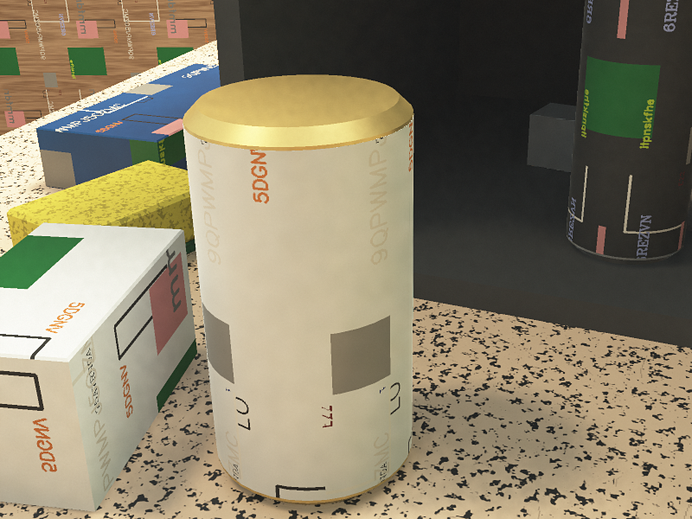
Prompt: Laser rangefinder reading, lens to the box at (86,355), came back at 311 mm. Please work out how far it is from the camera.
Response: Using the given value, 311 mm.

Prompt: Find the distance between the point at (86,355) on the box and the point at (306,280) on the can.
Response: It comes to 86 mm.

